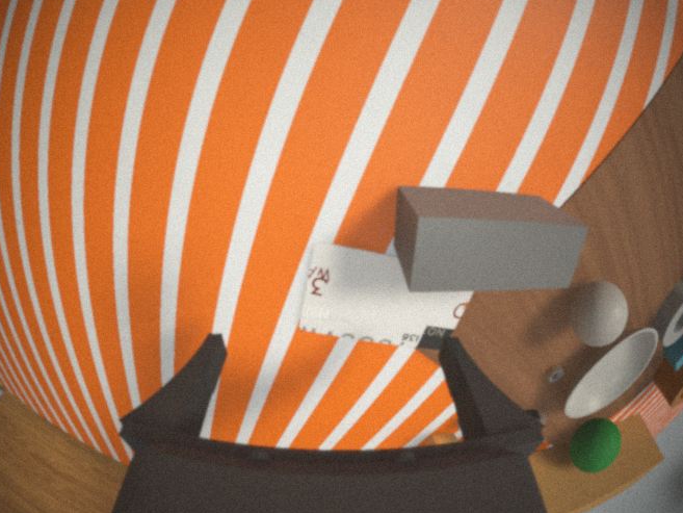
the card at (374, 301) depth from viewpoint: 15.4 centimeters
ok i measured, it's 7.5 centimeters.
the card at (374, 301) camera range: 7.5 centimeters
